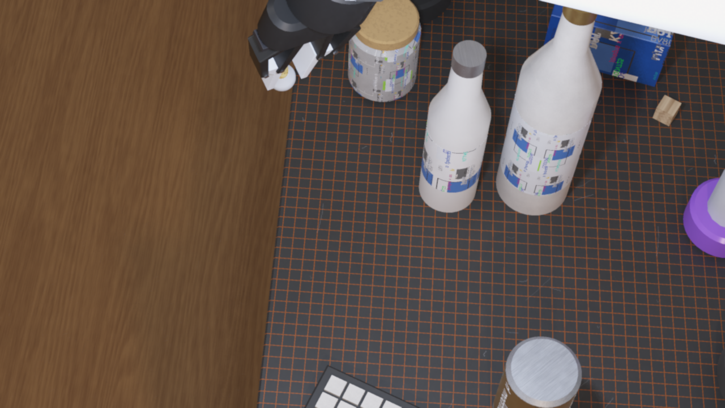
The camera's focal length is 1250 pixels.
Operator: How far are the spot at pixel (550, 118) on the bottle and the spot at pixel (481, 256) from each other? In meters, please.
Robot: 0.189 meters
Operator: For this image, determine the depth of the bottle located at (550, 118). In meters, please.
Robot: 1.145 meters
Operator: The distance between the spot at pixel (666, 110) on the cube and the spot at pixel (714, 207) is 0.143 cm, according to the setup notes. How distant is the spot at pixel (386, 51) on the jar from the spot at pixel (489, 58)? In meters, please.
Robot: 0.162 meters
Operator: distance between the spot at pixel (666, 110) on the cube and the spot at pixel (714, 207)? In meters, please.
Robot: That 0.143 cm doesn't fit this picture. I'd estimate 0.143 meters.
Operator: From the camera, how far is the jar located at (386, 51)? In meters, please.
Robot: 1.286 meters
